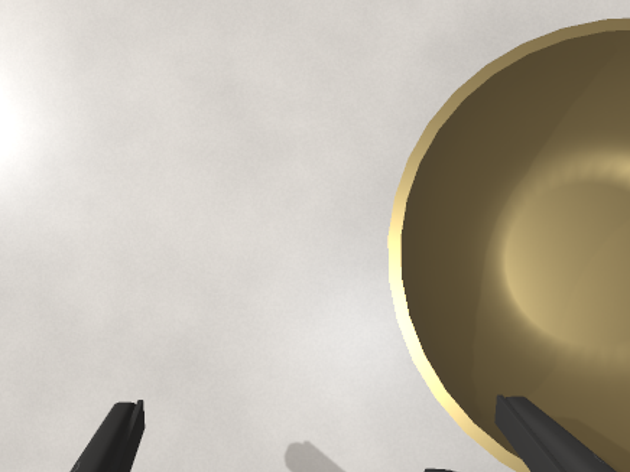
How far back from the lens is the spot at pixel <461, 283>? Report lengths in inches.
Maybe 6.8 inches.

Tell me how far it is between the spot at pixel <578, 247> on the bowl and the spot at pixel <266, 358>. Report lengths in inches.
It's about 3.7 inches.

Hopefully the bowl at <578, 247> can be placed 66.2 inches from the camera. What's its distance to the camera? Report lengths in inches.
Roughly 6.9 inches.

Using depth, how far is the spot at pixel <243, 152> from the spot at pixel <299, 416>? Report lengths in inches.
Straight line: 3.2 inches.

